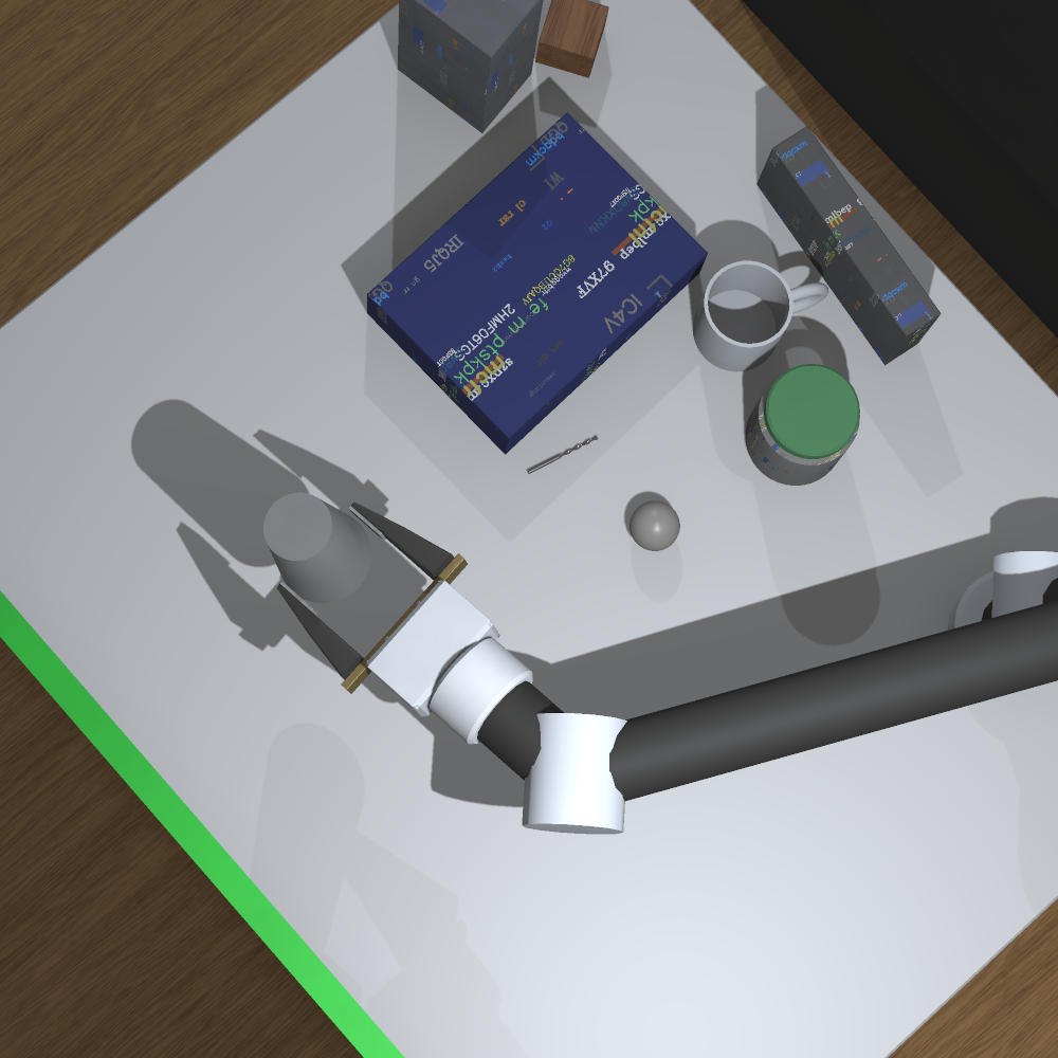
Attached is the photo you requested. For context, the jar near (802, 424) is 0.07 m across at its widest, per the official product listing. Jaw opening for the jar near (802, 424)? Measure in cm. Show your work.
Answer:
True span = 7.0 cm (from the question)
There's nothing to calculate: the width is 7.0 cm.
